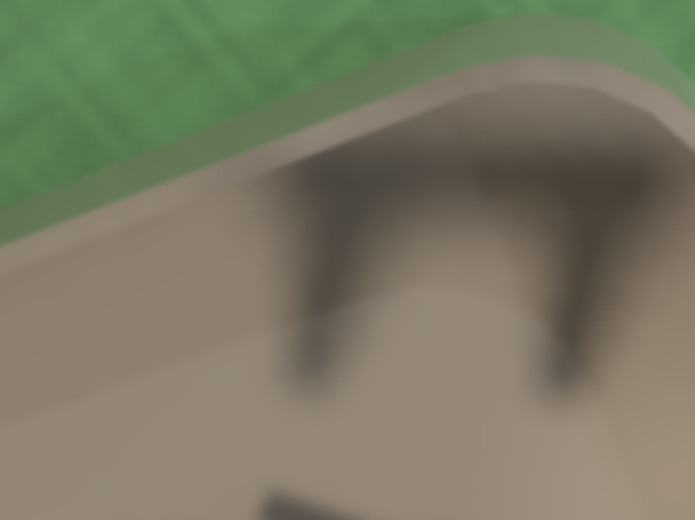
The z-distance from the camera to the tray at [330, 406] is 15.4 centimetres.
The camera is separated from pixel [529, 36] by 12.5 centimetres.
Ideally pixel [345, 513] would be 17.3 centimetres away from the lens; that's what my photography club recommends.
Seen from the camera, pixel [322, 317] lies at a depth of 15 centimetres.
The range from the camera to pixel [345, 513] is 16 centimetres.
